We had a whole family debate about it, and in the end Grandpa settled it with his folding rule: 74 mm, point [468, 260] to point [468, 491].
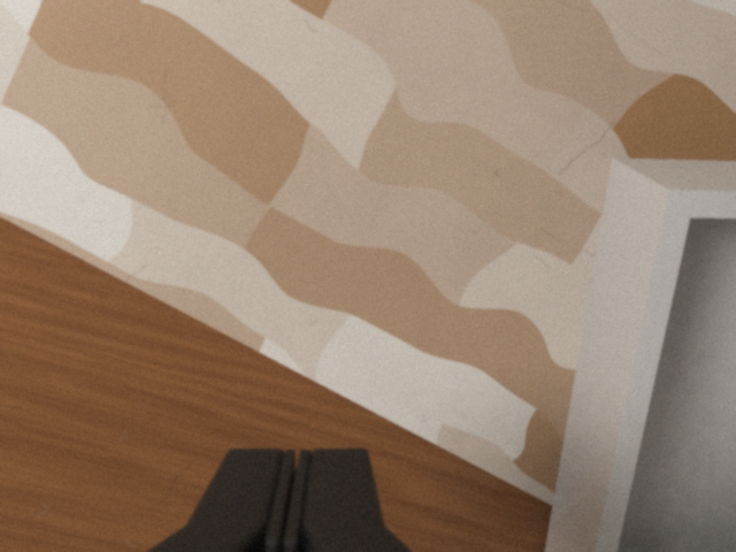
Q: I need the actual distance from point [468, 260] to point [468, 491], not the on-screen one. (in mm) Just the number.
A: 74
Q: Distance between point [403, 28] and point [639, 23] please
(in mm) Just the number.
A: 55
